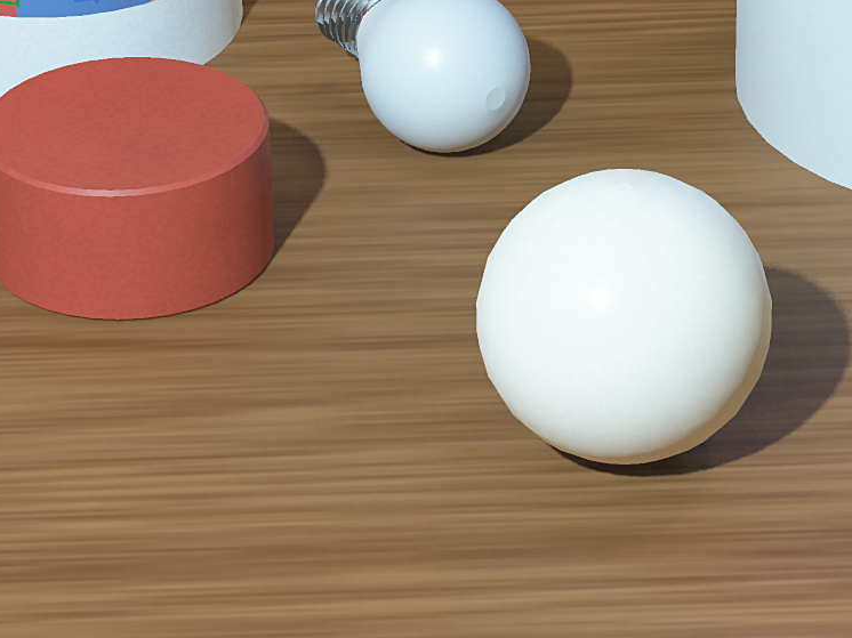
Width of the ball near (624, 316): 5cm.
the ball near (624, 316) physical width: 5cm.
